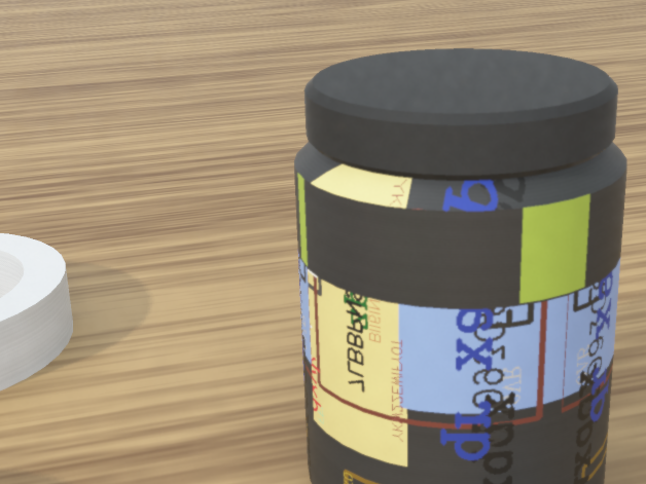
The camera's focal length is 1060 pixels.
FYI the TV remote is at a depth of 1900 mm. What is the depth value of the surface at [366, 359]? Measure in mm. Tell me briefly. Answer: It's about 247 mm away.
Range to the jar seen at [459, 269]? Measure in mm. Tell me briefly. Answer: I'd estimate 230 mm.
